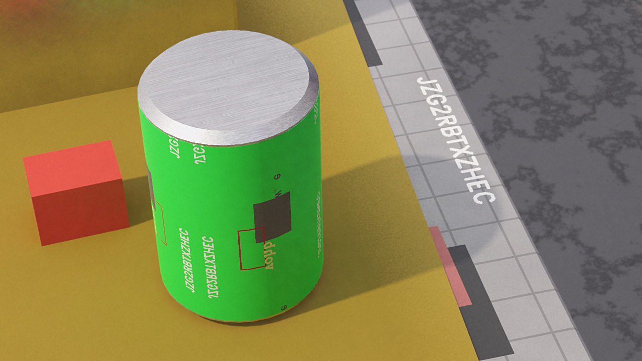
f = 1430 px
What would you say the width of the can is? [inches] 2.8
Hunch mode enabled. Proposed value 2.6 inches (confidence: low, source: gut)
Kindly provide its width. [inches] 2.8
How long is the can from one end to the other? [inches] 5
